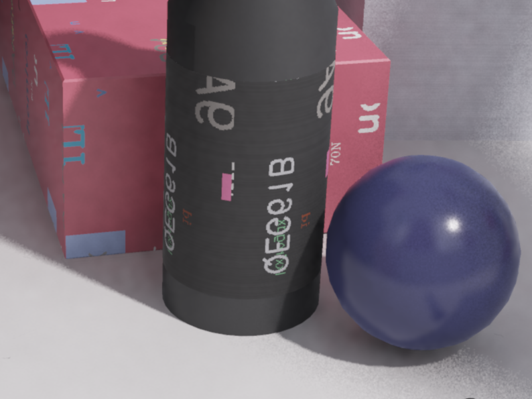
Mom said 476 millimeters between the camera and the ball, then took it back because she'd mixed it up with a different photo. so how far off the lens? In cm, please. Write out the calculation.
Physical size ≈ 6.5 cm
Edges: (325, 252), (520, 252)
Apparent size = 520 − 325 = 195 px
Focal length ≈ 1510 px
Distance = focal length × physical size / apparent size = 1510 × 6.5 / 195 = 50.3 cm
